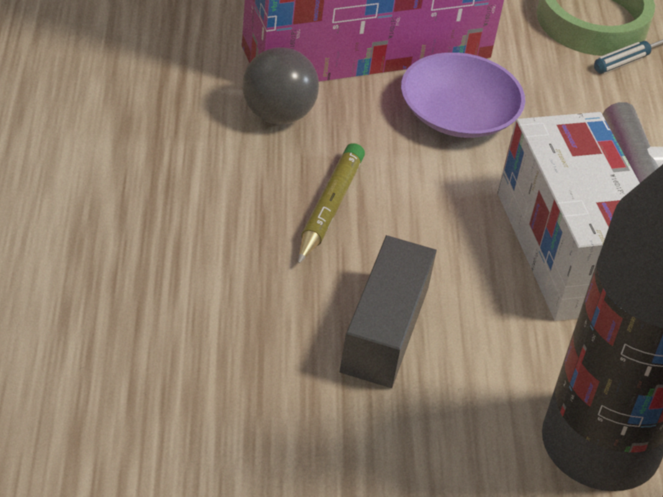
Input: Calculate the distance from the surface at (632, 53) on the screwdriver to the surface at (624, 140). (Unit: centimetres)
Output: 12.6 cm
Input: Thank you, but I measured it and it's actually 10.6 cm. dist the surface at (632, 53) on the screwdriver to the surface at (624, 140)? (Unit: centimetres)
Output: 10.6 cm
